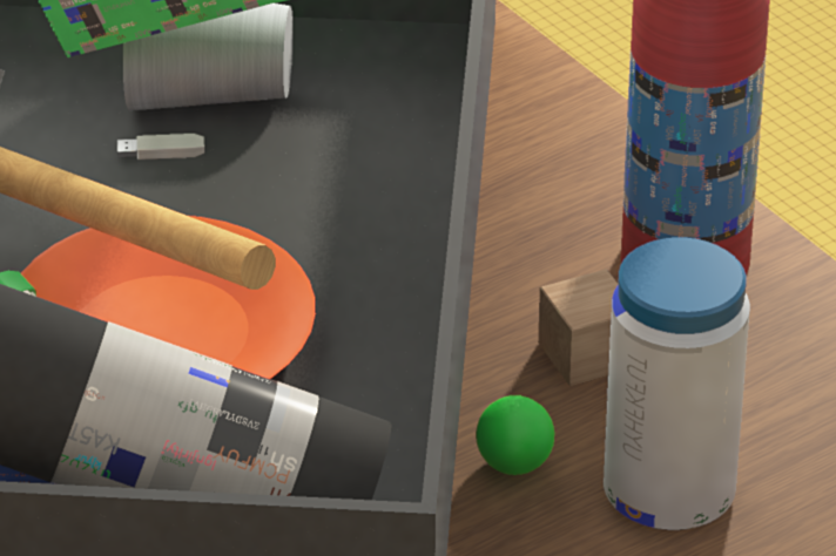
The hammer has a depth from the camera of 2m.
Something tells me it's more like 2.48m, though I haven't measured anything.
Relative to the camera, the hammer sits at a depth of 2m.
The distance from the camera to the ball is 1.91m.
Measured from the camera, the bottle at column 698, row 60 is 1.95m away.
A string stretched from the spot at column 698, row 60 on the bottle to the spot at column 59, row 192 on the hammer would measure 0.36m.
